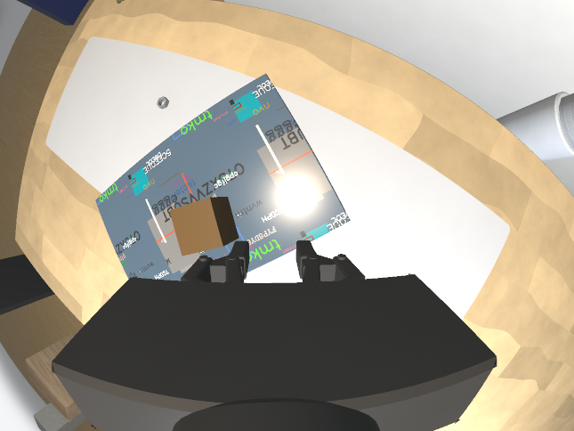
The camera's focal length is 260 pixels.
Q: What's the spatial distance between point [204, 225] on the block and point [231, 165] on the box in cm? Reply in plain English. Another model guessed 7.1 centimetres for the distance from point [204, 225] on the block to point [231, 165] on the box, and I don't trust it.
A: About 5.3 centimetres apart.
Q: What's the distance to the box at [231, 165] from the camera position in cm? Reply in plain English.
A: The box at [231, 165] sits about 18.4 centimetres away.
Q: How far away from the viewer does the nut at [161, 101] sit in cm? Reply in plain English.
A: 26 centimetres, roughly.
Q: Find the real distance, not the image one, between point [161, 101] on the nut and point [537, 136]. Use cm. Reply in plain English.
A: Just about 50.3 centimetres.
